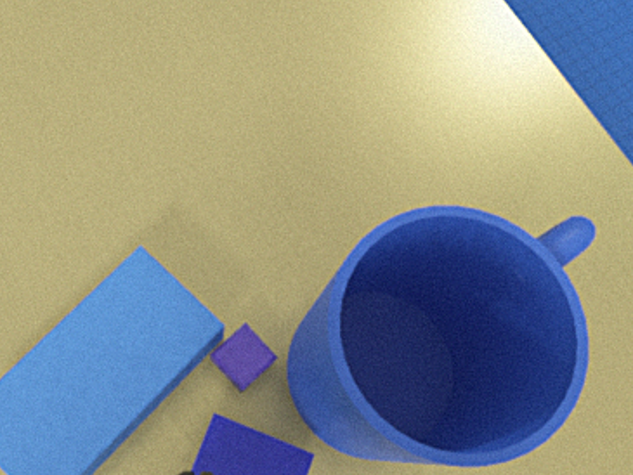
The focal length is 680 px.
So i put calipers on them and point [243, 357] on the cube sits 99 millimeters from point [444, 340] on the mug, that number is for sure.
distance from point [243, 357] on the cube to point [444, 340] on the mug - 99 millimeters
